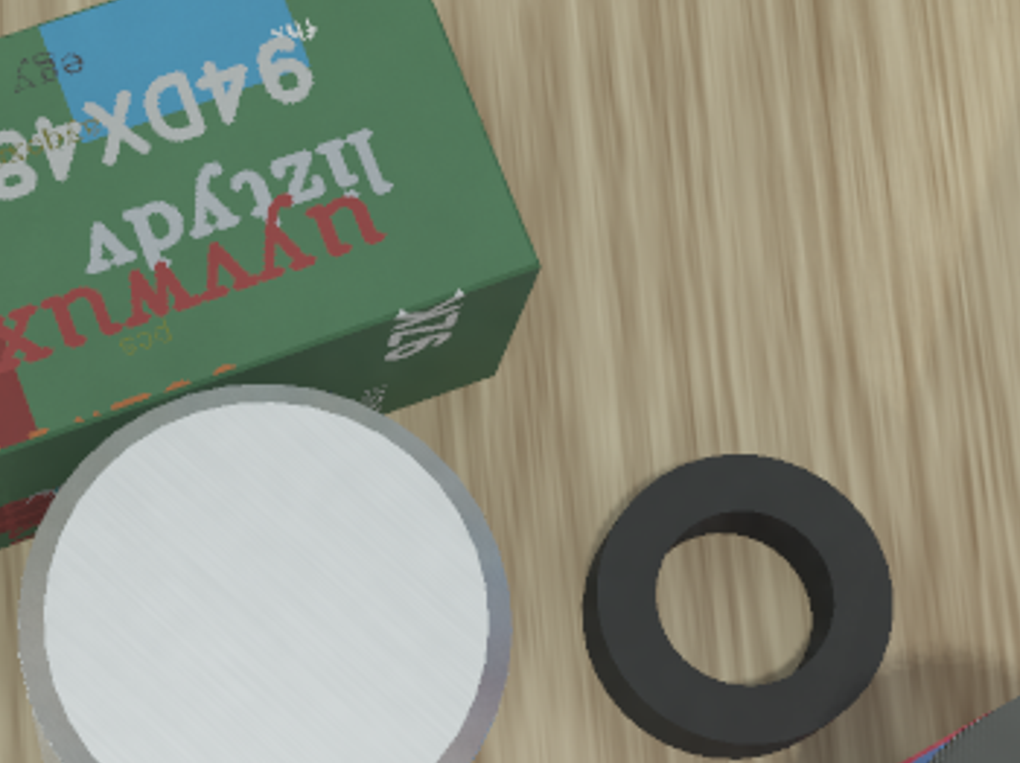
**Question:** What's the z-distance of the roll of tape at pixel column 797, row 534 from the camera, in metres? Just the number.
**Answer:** 0.542

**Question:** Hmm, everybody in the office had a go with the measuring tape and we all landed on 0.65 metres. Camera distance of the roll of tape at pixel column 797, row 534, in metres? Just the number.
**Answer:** 0.65

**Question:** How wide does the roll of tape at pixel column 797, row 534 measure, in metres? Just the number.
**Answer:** 0.067

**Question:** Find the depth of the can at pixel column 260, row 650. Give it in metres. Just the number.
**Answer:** 0.531

